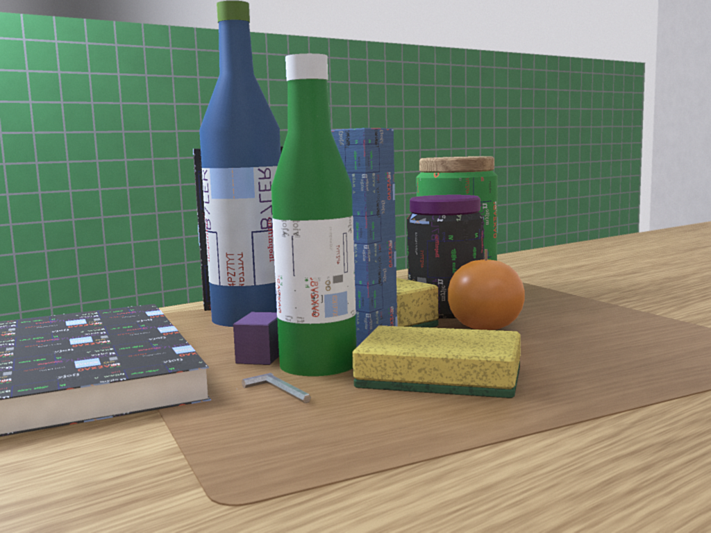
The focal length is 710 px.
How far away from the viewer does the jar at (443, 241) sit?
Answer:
In camera coordinates, the jar at (443, 241) has a depth of 66.4 centimetres.
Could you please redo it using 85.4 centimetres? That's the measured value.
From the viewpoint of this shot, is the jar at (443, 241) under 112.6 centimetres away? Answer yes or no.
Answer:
yes
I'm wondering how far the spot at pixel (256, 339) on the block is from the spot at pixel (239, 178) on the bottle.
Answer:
Straight-line distance, the spot at pixel (239, 178) on the bottle to the spot at pixel (256, 339) on the block: 22.3 centimetres.
